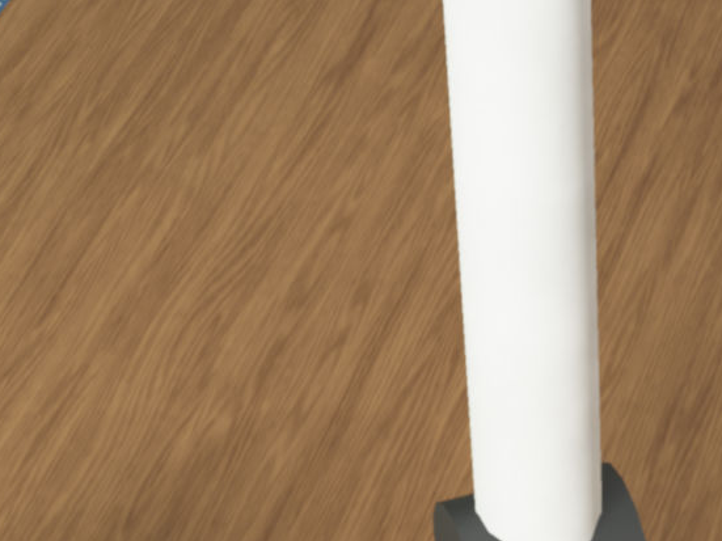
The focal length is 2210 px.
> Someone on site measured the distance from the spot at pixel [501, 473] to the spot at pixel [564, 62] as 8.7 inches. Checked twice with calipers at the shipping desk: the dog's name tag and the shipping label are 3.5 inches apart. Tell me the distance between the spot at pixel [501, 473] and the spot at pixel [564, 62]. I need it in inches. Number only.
8.7
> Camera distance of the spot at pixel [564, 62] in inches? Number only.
35.6
